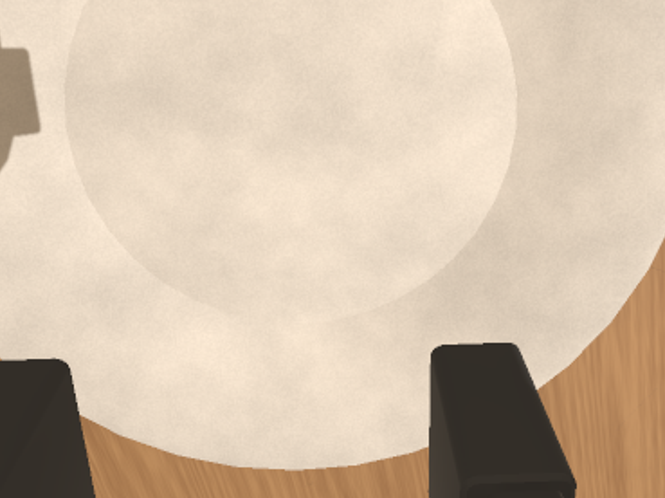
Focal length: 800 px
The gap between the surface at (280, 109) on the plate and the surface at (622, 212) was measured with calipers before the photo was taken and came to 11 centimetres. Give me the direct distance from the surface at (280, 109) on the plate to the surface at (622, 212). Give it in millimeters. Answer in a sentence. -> The 3D distance between the surface at (280, 109) on the plate and the surface at (622, 212) comes to 110mm.
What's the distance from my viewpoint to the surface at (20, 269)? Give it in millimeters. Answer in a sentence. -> The z-distance from the camera to the surface at (20, 269) is 251mm.
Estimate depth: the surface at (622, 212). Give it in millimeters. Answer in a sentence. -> The camera is separated from the surface at (622, 212) by 245mm.
